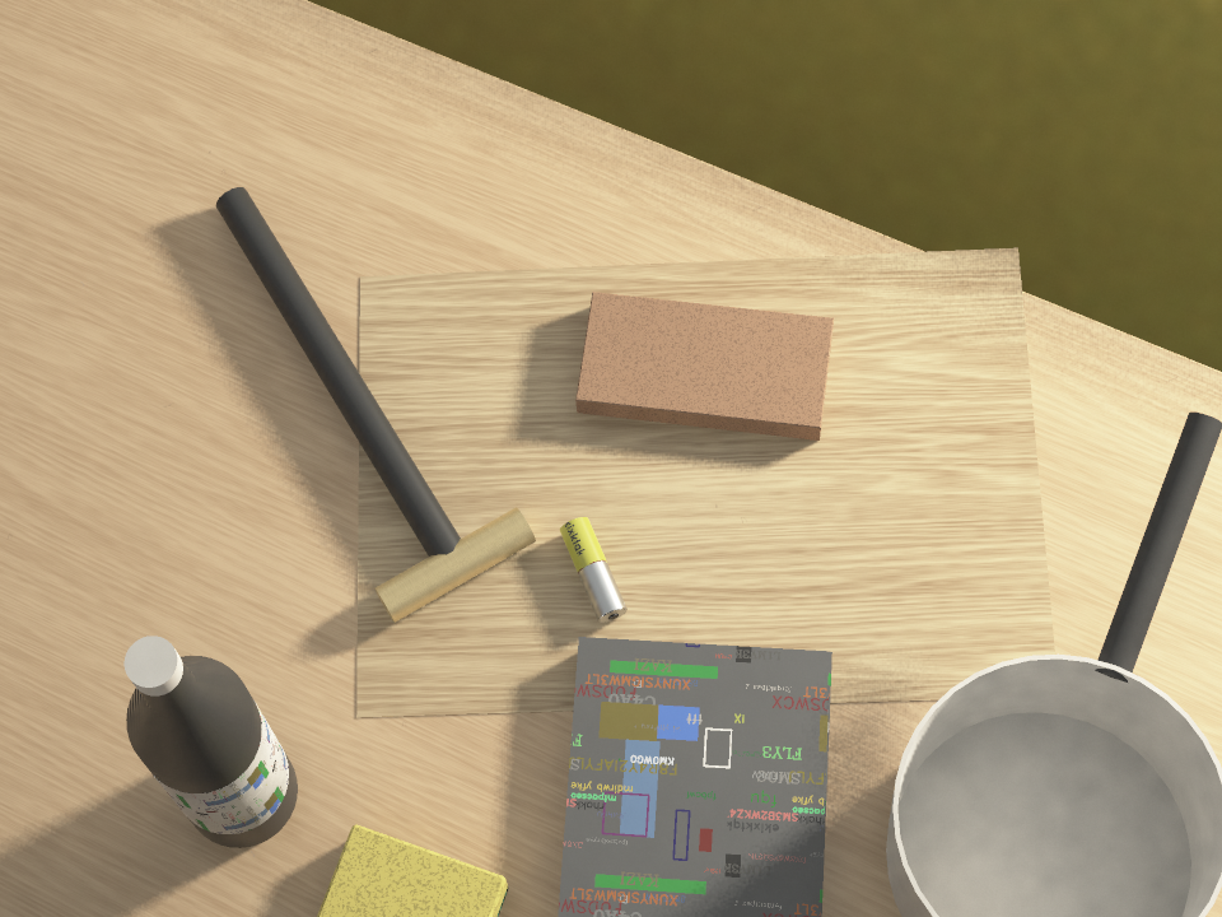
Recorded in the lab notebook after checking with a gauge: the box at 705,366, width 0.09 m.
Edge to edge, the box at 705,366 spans 0.09 m.
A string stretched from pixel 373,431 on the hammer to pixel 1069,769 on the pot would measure 0.53 m.
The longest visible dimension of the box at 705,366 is 0.17 m.
